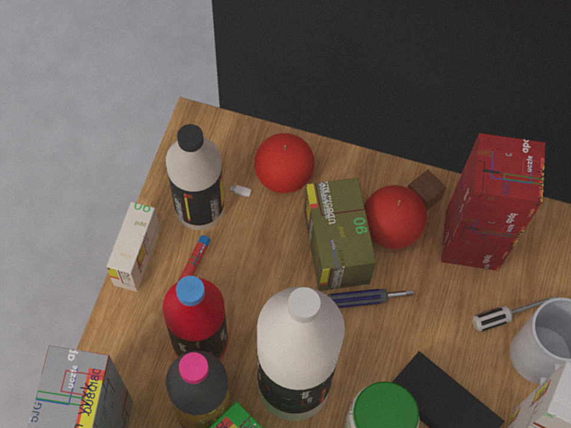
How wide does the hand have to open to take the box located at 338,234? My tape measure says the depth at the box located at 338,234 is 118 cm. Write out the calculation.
Depth = 118.0 cm, as given
Endpoints: (309, 239), (368, 228)
Size in pixels = √((368 - 309)² + (239 - 228)²) = 60 px
Focal length ≈ 950 px
Actual size = depth × size in pixels / focal length = 118.0 × 60 / 950 = 7.5 cm
